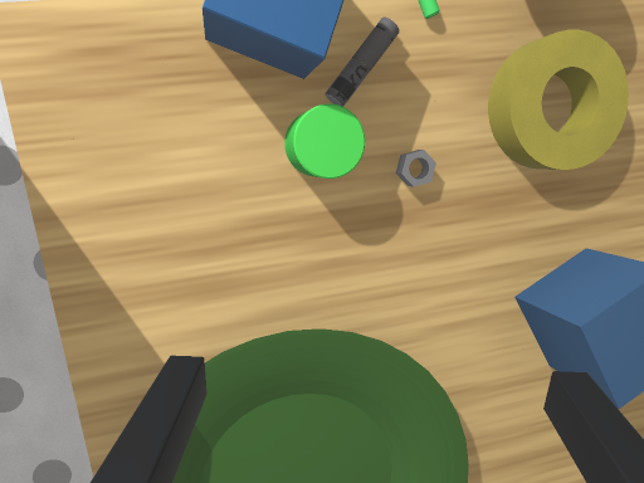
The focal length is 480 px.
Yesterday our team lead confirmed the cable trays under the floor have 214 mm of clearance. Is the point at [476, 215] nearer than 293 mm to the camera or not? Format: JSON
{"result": true}
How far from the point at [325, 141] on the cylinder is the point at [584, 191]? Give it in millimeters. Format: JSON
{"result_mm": 157}
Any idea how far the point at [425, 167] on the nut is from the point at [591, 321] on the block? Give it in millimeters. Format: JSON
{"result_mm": 104}
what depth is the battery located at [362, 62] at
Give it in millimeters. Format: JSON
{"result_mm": 217}
